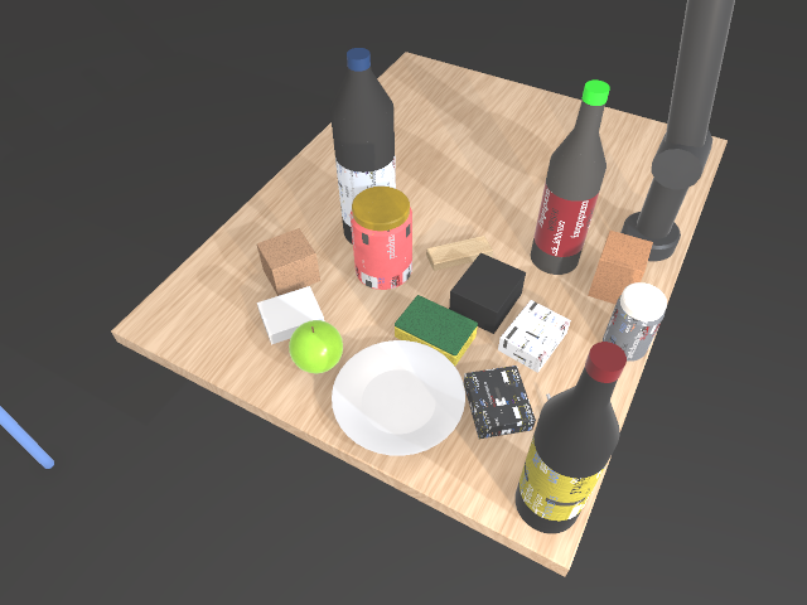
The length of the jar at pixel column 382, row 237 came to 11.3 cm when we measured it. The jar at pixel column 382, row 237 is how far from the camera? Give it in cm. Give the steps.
Actual size = 11.3 cm (from the question)
Endpoints: (381, 187), (381, 289)
Size in pixels = 289 - 187 = 102 px
Focal length: about 630 px
Distance from the camera = focal length * actual size / size in pixels = 630 * 11.3 / 102 = 69.8 cm
